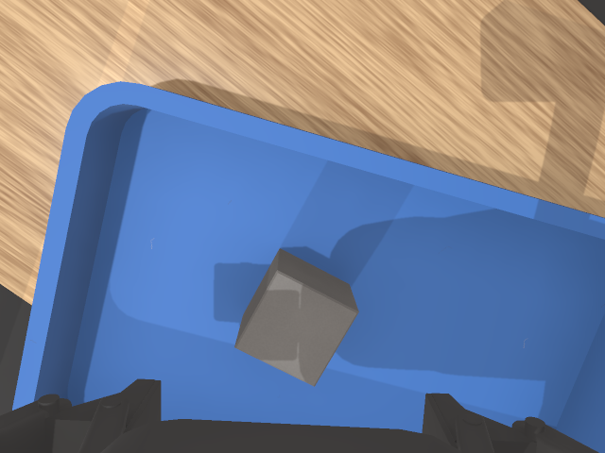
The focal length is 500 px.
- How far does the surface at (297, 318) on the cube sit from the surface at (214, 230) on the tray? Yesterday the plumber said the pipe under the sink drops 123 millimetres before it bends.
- 60 millimetres
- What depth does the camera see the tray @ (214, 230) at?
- 232 millimetres
